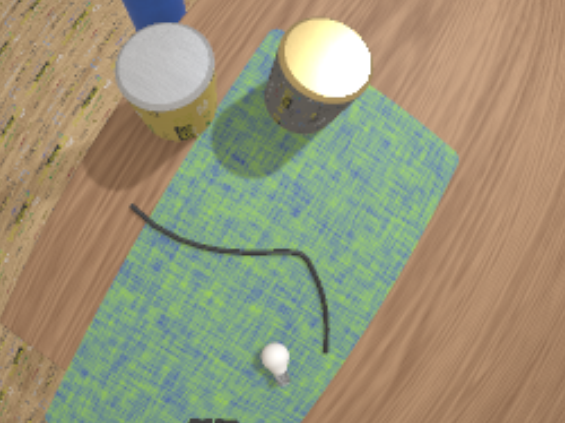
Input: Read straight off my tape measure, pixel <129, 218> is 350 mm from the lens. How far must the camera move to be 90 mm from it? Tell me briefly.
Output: It works out to 260 mm.
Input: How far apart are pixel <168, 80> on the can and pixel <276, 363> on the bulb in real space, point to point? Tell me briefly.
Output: Straight line: 261 mm.
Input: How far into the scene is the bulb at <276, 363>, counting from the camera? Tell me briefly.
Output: 339 mm from the camera.
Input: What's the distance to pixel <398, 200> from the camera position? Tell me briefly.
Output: Depth: 391 mm.
